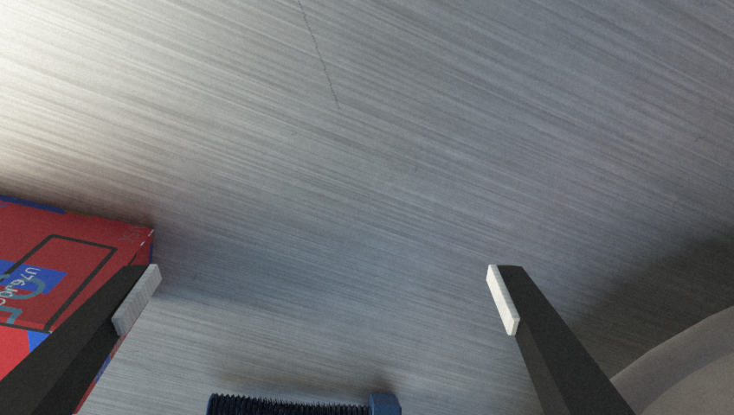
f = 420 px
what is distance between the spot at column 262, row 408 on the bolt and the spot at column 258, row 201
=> Just about 86 mm.
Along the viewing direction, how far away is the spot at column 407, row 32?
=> 109 mm, roughly.
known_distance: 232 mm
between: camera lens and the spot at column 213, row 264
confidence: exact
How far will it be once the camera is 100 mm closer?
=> Going by the figure you gave, it's 132 mm.
